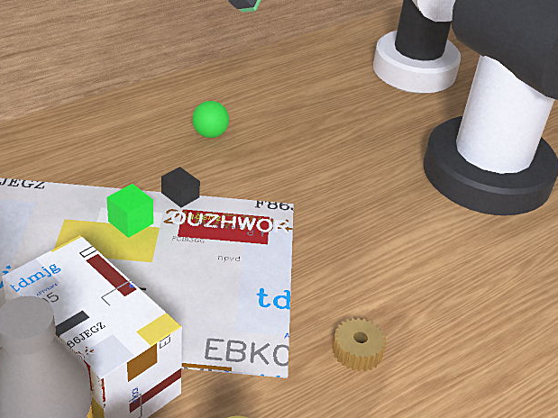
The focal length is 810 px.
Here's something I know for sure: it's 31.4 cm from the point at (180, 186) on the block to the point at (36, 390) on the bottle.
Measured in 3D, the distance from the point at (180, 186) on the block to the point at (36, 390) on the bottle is 31.4 cm.
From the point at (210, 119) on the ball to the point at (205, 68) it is 13.6 cm.
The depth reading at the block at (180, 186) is 67.1 cm.
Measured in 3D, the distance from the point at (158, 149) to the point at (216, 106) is 6.7 cm.
